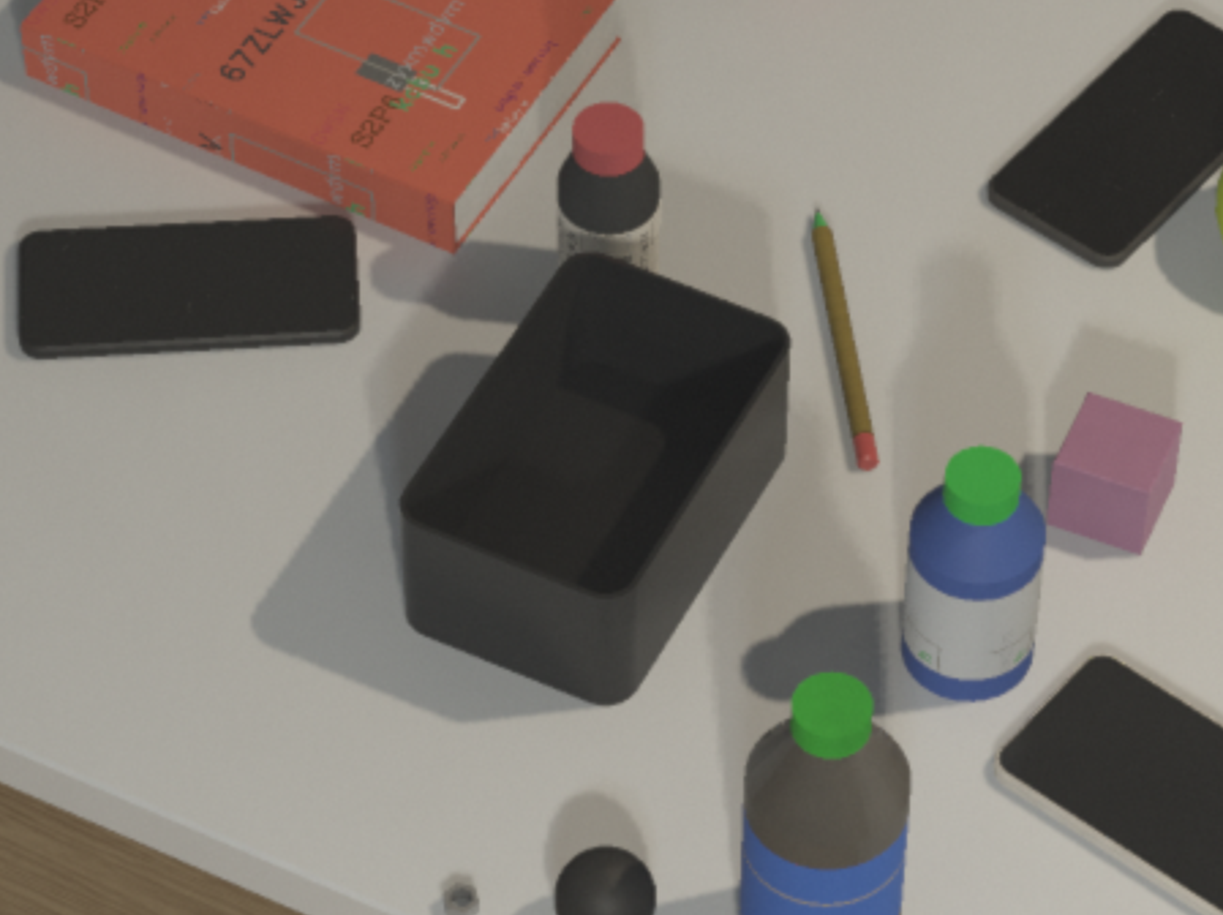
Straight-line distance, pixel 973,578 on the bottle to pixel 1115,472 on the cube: 11 cm.
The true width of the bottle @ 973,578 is 5 cm.
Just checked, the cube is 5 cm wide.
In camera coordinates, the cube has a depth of 206 cm.
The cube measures 5 cm across.
